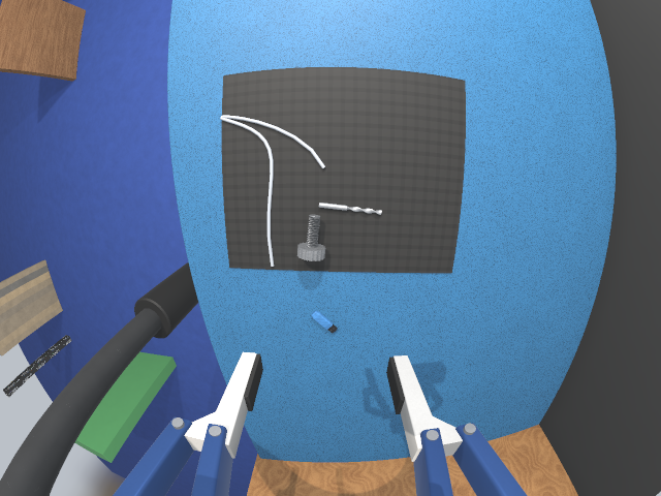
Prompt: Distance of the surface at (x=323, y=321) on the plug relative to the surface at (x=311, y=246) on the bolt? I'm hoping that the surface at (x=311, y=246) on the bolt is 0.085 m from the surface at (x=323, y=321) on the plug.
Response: 0.133 m.

